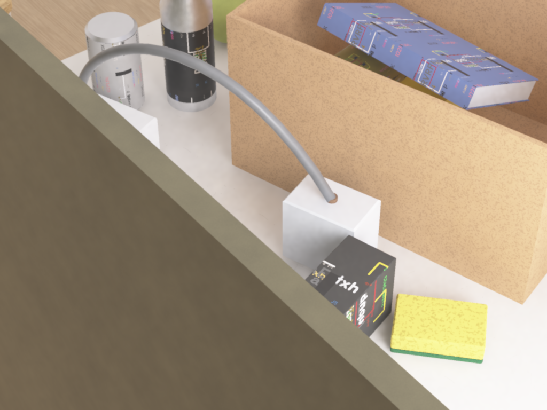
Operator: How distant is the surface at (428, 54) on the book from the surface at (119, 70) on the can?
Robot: 15.9 inches
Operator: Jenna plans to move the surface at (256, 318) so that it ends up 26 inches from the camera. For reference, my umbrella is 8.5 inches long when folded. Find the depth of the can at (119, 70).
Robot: 58.2 inches
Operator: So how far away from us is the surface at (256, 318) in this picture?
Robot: 27.4 inches
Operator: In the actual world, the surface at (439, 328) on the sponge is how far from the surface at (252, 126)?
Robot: 13.4 inches
